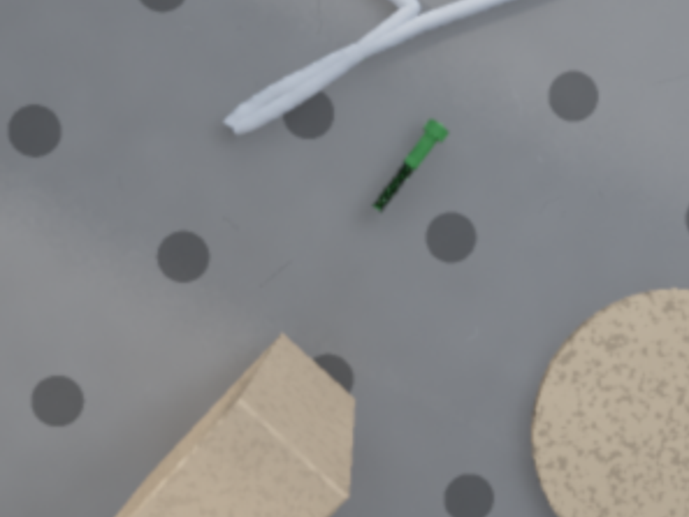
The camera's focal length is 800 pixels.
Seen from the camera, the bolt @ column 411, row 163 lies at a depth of 24.6 cm.
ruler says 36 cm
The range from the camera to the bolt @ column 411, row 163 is 36 cm.
